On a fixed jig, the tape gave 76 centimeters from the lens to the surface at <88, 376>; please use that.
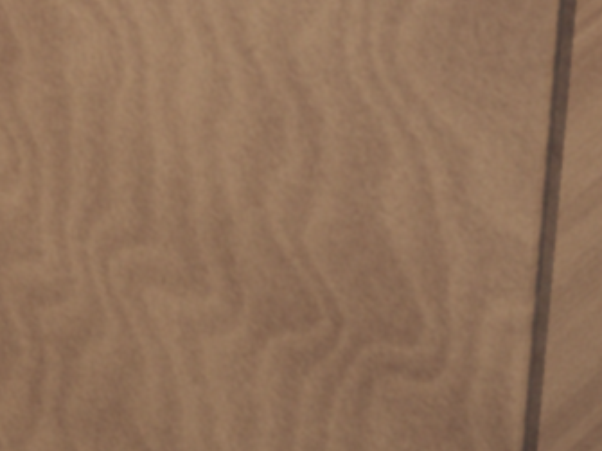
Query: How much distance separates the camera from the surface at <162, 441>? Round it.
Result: around 75 centimeters
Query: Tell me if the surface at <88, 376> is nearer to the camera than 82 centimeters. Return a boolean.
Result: true
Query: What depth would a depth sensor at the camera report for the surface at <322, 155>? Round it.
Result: around 61 centimeters
